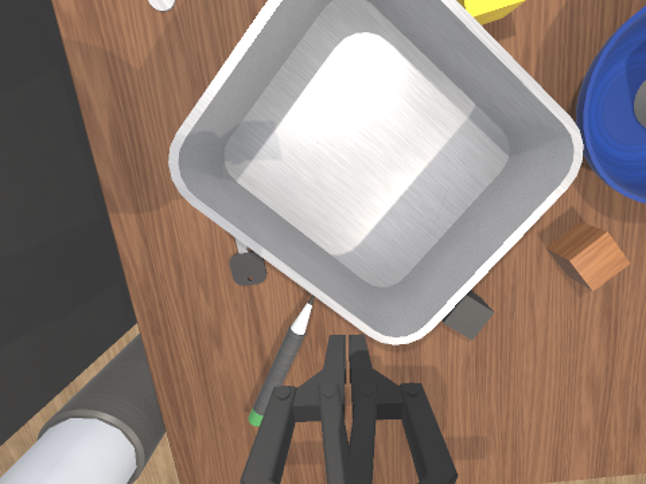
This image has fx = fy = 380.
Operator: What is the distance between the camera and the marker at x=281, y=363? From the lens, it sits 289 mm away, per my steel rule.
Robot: 289 mm.
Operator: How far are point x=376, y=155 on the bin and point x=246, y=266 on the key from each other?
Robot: 123 mm.
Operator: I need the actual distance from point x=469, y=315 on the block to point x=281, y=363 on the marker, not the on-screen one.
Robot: 143 mm.
